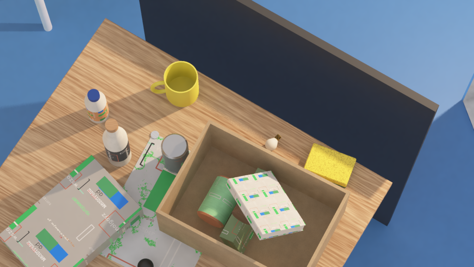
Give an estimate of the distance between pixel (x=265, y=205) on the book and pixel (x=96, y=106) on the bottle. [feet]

1.7 ft

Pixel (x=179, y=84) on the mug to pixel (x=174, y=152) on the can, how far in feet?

0.8 ft

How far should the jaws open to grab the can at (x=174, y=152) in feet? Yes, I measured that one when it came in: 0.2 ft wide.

0.2 ft

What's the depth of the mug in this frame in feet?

10.4 ft

